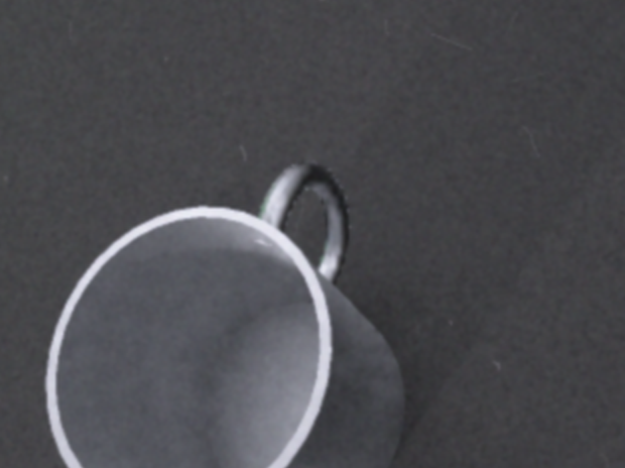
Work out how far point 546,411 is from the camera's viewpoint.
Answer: 287 millimeters
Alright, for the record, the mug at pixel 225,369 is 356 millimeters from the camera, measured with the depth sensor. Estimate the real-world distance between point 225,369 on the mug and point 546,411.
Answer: 147 millimeters
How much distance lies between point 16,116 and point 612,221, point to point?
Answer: 358 millimeters
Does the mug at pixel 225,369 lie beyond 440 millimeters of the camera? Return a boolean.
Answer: false
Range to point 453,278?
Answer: 343 millimeters
